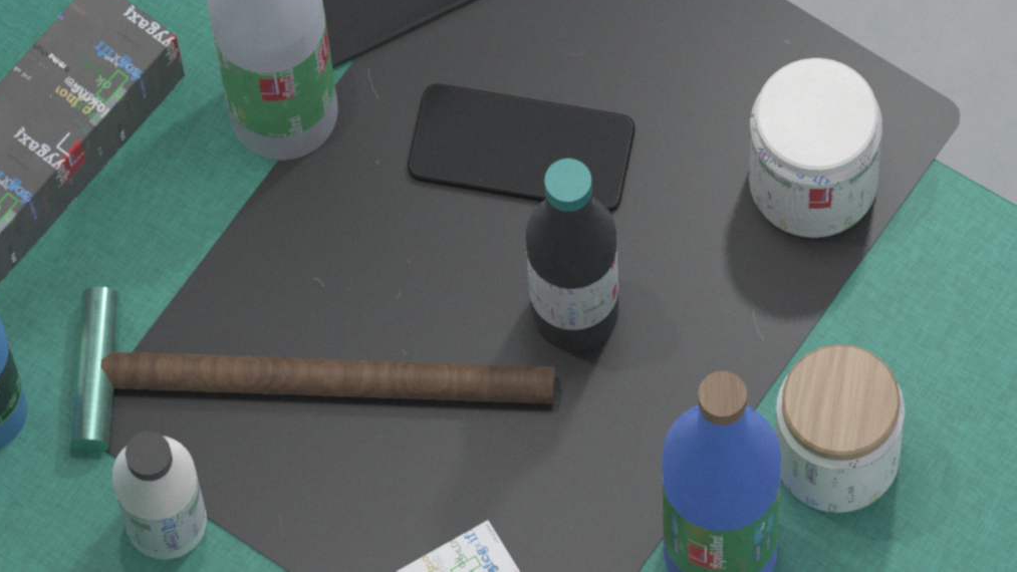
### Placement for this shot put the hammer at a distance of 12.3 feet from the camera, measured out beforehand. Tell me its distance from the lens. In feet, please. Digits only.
12.3

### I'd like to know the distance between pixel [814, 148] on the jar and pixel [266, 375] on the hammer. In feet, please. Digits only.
1.3

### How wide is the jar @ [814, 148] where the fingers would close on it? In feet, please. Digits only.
0.3

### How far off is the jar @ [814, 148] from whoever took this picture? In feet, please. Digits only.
12.1

